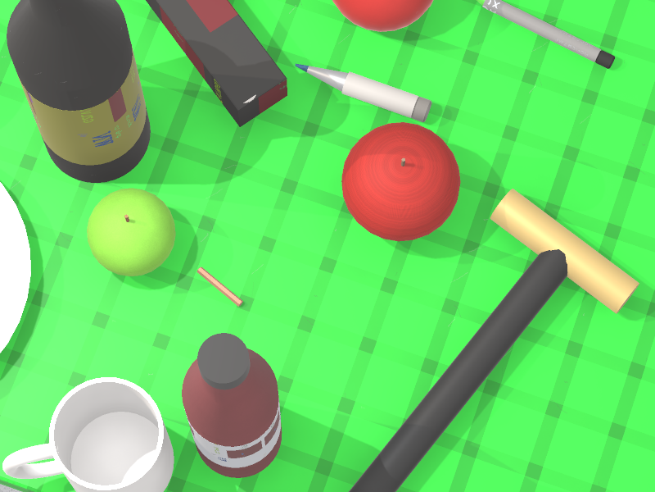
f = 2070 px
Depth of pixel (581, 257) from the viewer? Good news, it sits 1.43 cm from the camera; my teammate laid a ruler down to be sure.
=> That 1.43 cm doesn't fit this picture. I'd estimate 1.43 meters.
